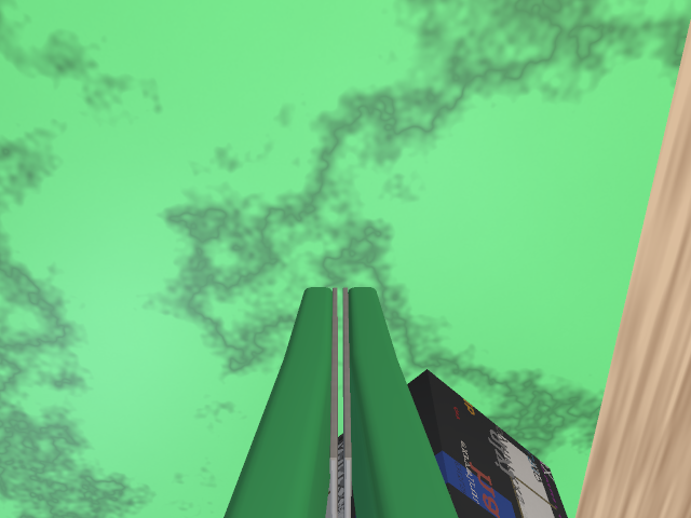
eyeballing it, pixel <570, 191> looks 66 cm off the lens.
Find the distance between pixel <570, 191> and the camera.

Pixel <570, 191> has a depth from the camera of 15.5 cm.

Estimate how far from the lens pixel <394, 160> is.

The camera depth at pixel <394, 160> is 15.1 cm.

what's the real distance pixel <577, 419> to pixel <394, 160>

A string stretched from pixel <577, 419> to pixel <394, 160> would measure 10.1 cm.

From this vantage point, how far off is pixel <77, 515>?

Pixel <77, 515> is at a depth of 21.1 cm.

